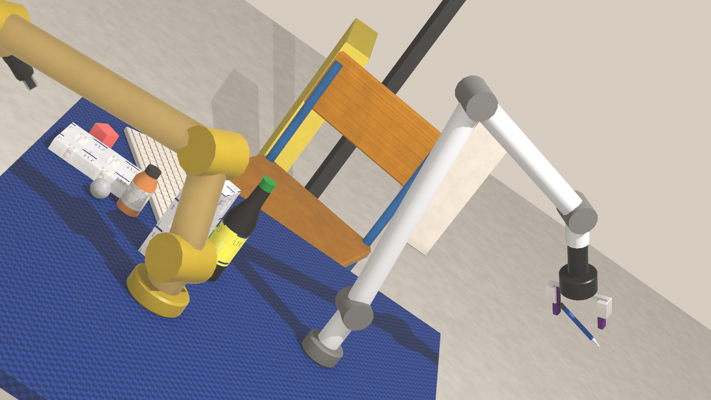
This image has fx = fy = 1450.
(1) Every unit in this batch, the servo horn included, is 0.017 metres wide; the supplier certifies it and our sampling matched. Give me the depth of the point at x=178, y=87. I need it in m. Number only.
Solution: 5.69
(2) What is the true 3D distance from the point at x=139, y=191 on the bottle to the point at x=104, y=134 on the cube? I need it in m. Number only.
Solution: 0.23
